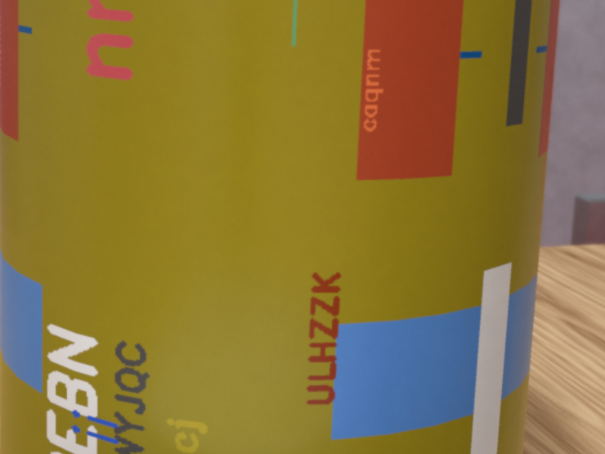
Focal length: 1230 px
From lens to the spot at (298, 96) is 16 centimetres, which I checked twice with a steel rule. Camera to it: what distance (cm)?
Depth: 16 centimeters.
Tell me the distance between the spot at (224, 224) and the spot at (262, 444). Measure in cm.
Straight line: 3.1 centimeters.
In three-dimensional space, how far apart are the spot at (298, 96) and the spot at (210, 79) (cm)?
Straight line: 1.2 centimeters.
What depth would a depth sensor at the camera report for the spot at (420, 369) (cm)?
17.5 centimeters.
